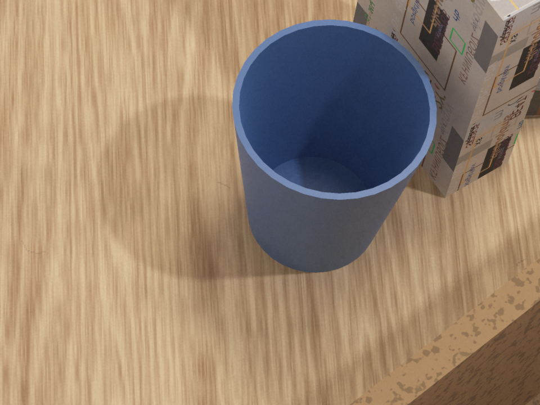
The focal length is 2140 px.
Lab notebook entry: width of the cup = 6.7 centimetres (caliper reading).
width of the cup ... 6.7 centimetres
